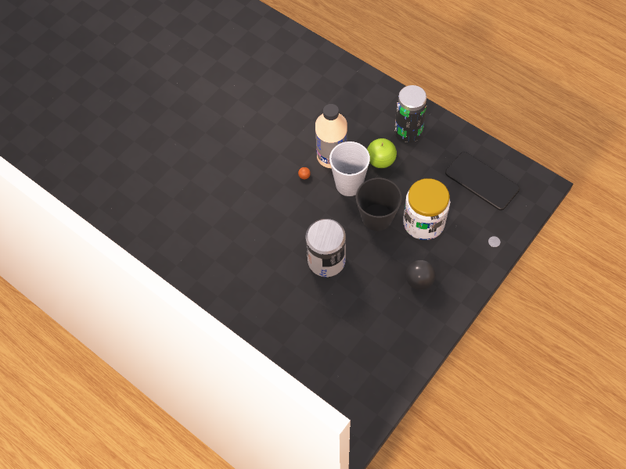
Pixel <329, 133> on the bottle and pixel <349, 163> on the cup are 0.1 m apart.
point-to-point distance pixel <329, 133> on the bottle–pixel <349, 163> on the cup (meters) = 0.1
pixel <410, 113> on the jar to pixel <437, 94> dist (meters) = 1.2
